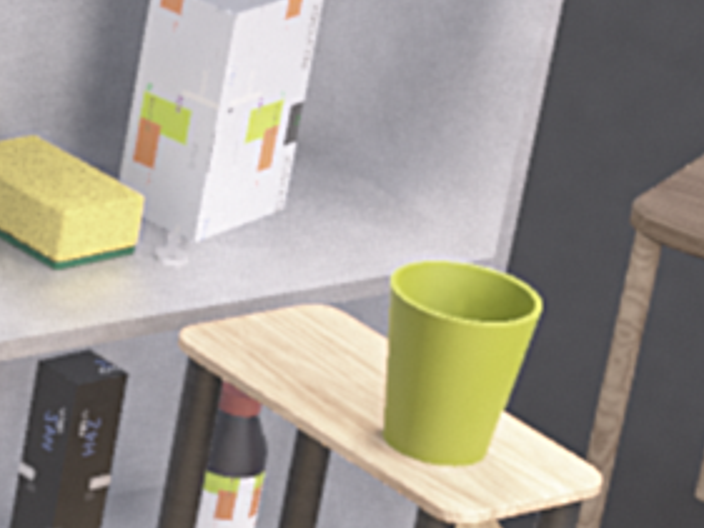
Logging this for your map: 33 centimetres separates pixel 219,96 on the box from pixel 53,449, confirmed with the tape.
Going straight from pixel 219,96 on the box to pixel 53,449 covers 33 centimetres.
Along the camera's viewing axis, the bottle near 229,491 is 442 centimetres out.
